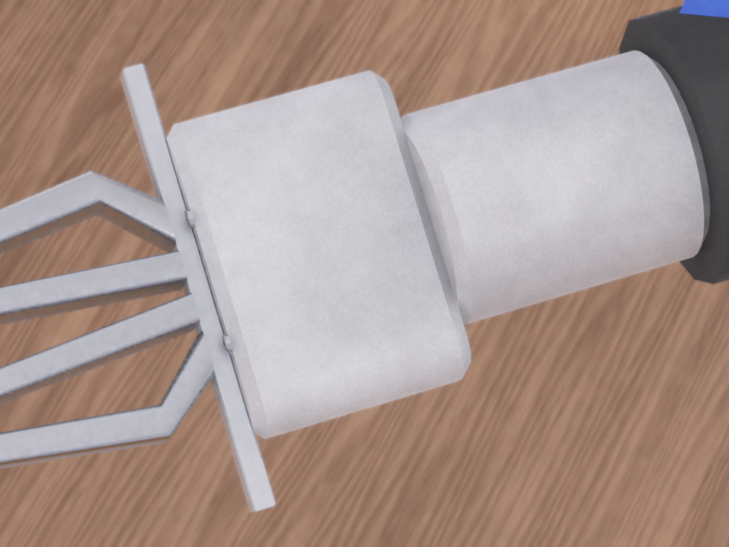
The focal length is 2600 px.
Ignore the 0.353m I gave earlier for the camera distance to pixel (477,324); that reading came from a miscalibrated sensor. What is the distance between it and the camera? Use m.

1.627

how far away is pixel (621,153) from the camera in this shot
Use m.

0.678

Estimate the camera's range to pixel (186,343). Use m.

1.626

